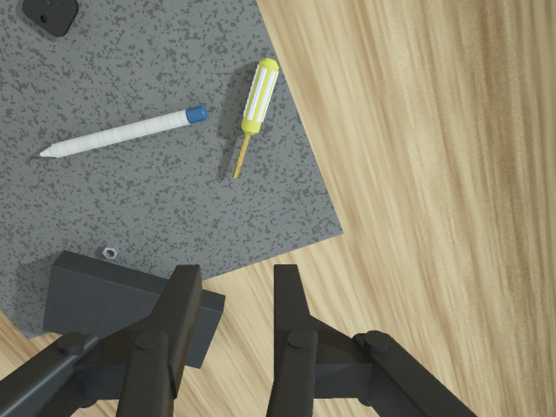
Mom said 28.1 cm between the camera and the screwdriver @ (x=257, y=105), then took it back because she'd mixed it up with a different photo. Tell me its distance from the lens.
24.6 cm

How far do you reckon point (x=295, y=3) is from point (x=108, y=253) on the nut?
21.6 cm

